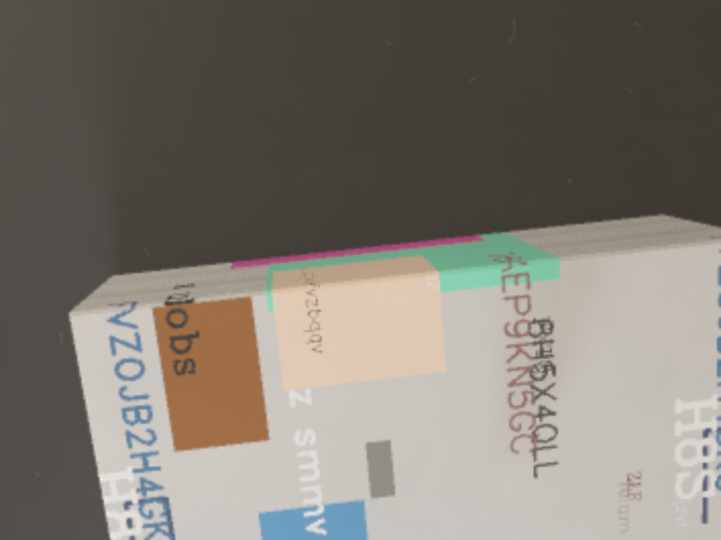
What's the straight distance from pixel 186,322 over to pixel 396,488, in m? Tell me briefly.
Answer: Straight line: 0.066m.
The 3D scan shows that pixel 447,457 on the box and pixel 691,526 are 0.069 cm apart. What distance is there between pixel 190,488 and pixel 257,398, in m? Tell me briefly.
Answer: roughly 0.028m
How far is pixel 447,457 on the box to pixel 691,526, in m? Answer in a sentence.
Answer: About 0.069m, going by the photo. Is 0.069 cm a typo?
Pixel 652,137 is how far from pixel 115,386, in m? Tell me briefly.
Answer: Just about 0.164m.
